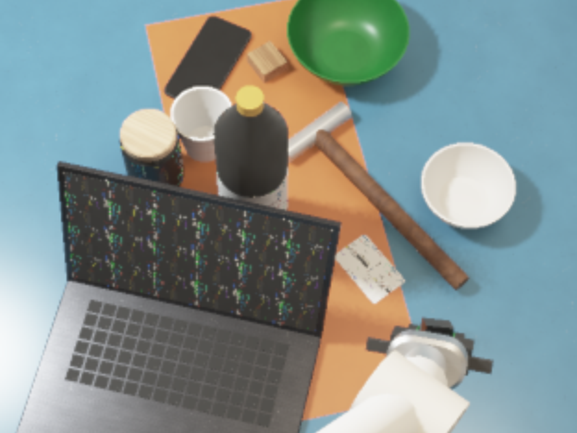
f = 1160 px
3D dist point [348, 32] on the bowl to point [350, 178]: 0.8 ft
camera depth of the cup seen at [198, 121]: 5.3 ft
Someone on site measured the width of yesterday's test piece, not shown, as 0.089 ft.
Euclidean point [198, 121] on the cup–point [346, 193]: 0.7 ft
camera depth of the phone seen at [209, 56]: 5.5 ft
